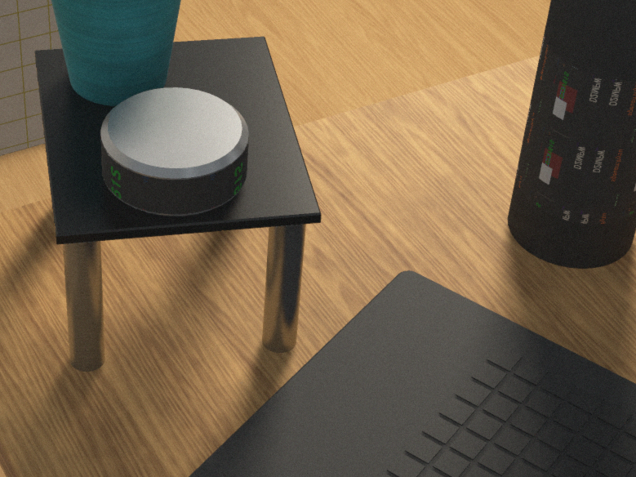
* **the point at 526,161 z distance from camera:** 100.8 cm.
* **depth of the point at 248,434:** 87.8 cm.
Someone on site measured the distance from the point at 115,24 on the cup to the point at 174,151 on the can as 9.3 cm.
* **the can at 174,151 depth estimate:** 84 cm.
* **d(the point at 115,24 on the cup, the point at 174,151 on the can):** 9.3 cm.
